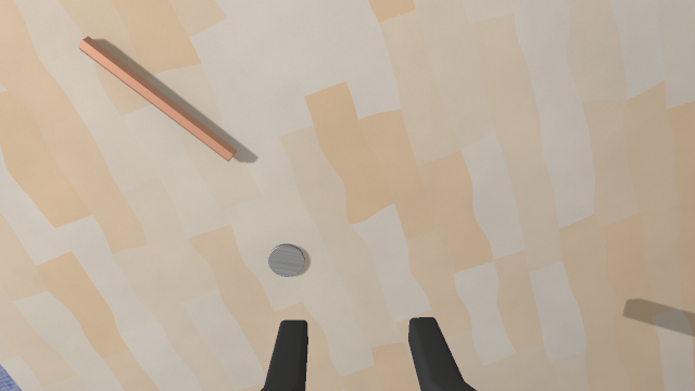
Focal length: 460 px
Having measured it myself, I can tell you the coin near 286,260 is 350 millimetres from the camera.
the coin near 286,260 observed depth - 350 millimetres
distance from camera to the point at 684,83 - 319 millimetres
